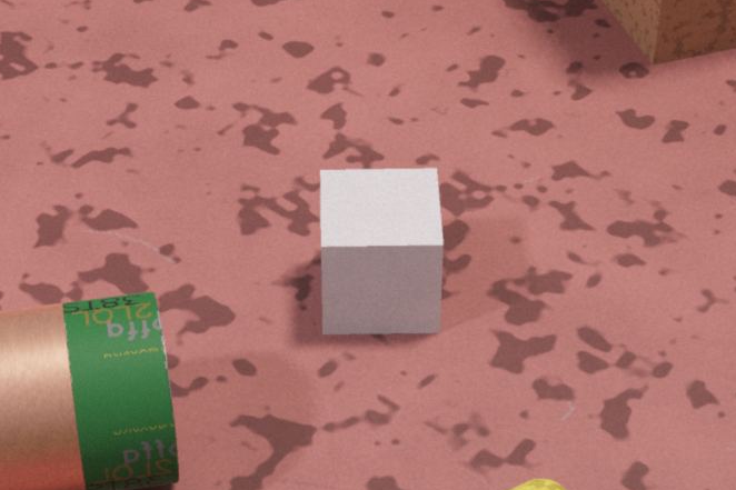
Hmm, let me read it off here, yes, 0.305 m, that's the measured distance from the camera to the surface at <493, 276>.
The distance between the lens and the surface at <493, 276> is 0.305 m.
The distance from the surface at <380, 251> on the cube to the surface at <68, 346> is 0.054 m.
